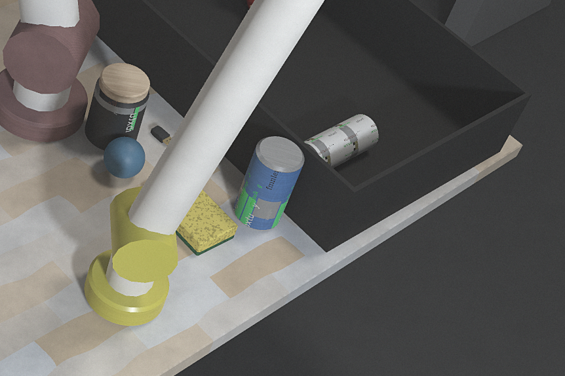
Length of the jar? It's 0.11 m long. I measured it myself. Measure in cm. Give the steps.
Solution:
Actual size ≈ 11.0 cm (from the question)
Answer: 11.0 cm
